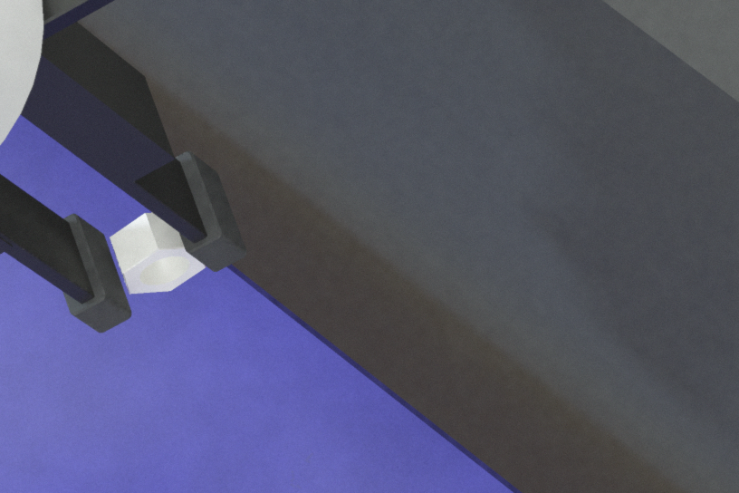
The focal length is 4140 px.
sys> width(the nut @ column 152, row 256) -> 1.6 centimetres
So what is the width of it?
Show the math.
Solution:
True size = 1.6 cm, as given
So the width is 1.6 cm.
